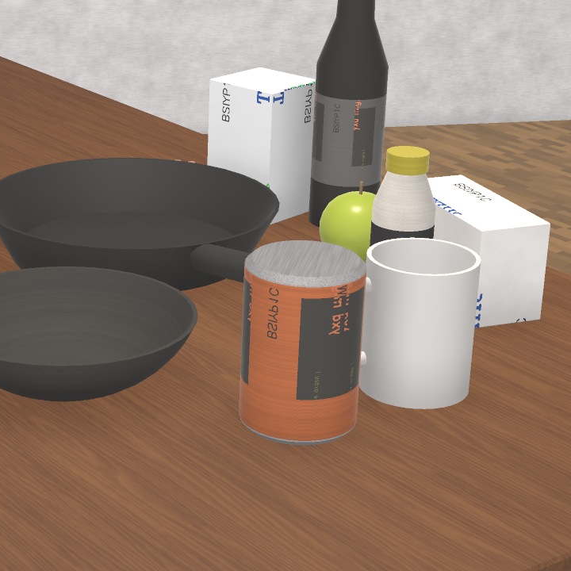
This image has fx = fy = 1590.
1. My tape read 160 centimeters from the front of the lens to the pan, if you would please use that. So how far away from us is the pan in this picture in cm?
160
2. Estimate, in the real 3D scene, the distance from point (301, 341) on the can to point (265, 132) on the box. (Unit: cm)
49.8
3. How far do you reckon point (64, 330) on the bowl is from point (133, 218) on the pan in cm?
31.8
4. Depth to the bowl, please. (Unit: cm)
130.4
